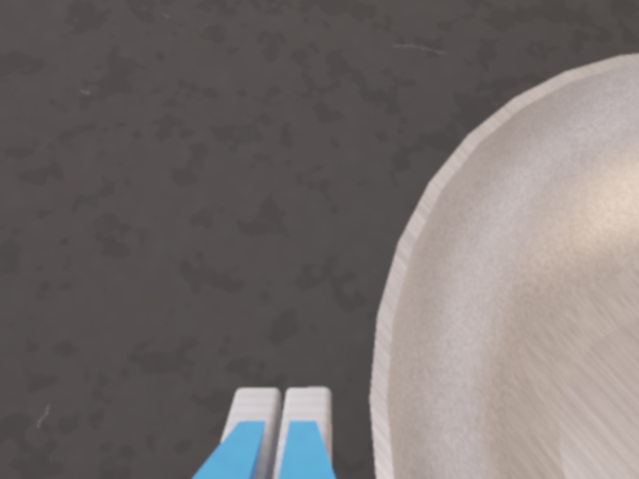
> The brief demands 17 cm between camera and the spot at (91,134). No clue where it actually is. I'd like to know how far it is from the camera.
19 cm
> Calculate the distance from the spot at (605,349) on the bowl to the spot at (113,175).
15 cm
